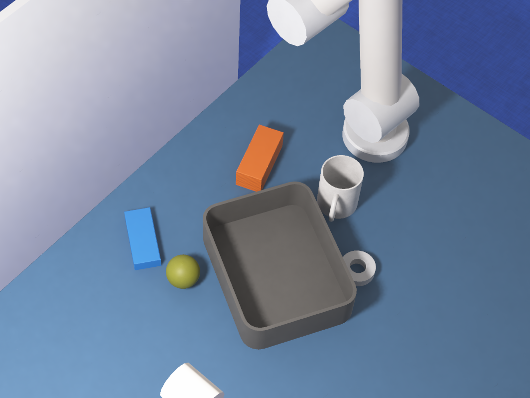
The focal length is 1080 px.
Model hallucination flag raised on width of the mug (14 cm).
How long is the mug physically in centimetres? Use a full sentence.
Along its longest axis, the mug measures 13 cm.
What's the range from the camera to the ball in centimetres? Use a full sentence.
Along the camera's viewing axis, the ball is 206 cm out.
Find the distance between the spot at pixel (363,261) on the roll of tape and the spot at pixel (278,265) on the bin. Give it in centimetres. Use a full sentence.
Going straight from the spot at pixel (363,261) on the roll of tape to the spot at pixel (278,265) on the bin covers 17 cm.
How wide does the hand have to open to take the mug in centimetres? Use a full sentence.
Width-wise, the mug comes in at 8 cm.
